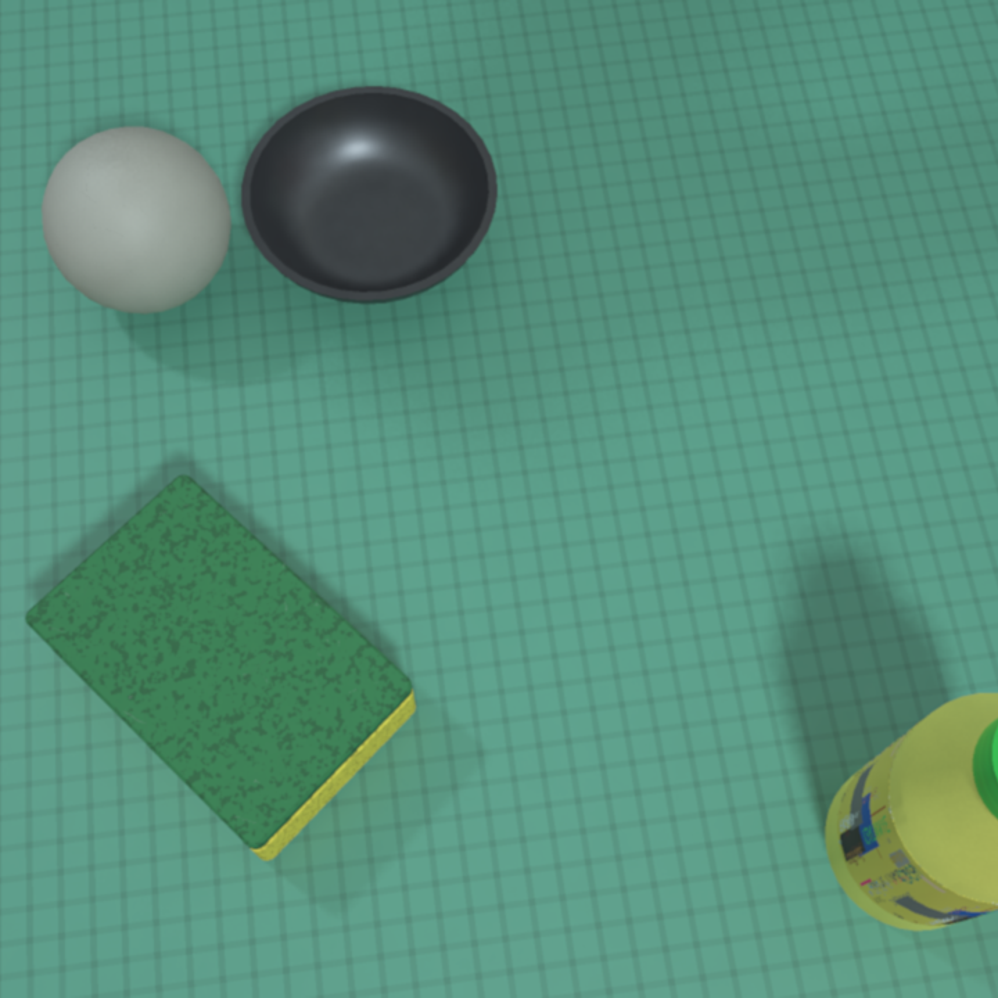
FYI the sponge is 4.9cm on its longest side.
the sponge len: 4.9cm.
